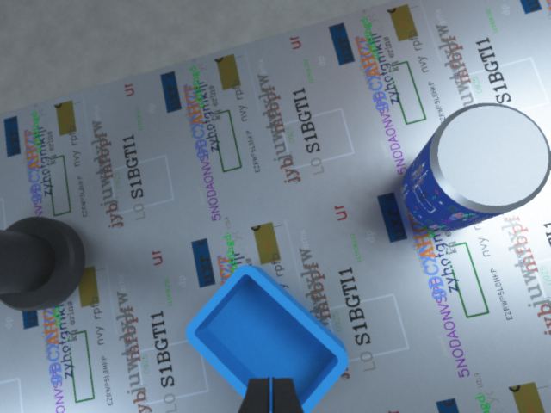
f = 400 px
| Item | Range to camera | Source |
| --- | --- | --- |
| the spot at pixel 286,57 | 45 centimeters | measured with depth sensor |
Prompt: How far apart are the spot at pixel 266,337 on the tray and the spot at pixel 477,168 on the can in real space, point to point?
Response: 25 centimeters.

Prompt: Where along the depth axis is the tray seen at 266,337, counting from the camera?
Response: 40 centimeters.

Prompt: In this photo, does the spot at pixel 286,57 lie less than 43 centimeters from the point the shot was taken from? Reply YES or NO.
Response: NO.

